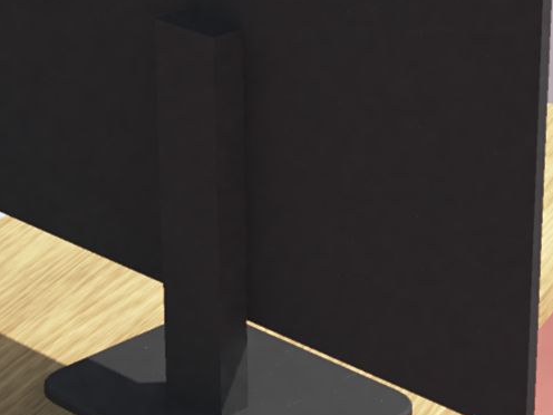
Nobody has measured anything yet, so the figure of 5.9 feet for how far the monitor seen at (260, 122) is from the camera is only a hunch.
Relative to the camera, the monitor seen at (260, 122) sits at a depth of 4.7 feet.
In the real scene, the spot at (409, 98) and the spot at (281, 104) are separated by 0.4 feet, point to point.
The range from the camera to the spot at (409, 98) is 4.4 feet.
